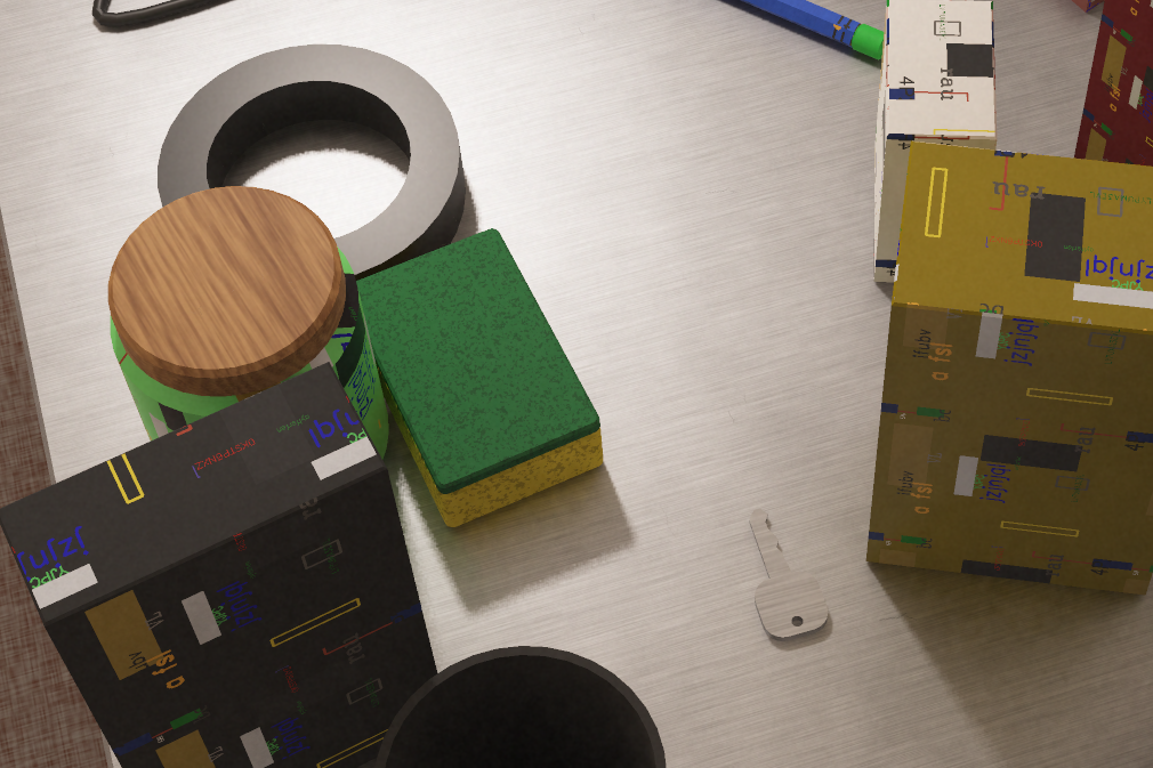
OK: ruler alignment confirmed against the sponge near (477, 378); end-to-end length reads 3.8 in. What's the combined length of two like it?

7.6 in

